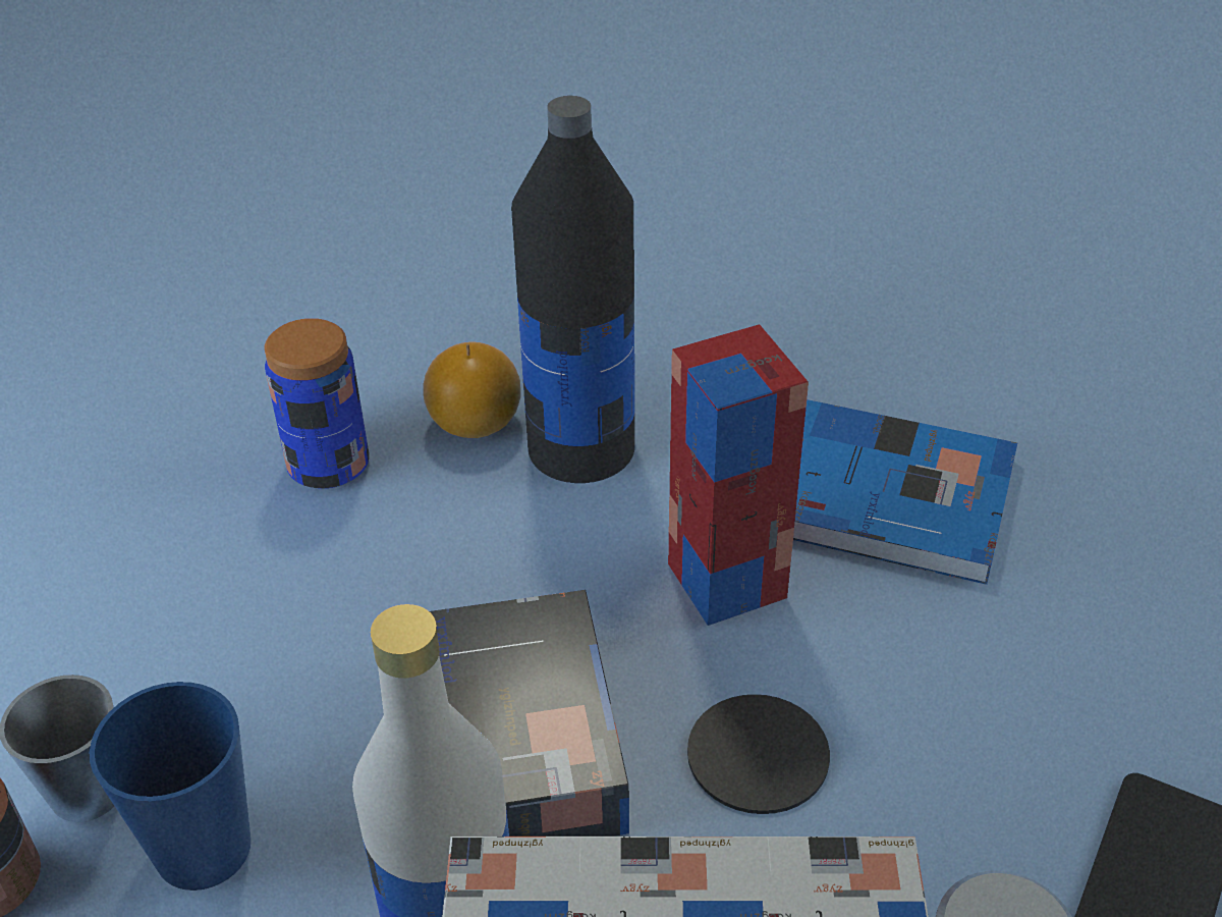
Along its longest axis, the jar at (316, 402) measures 5.4 inches.
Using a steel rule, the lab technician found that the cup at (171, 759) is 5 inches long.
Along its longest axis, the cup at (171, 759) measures 5 inches.
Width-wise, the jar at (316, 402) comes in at 2.5 inches.
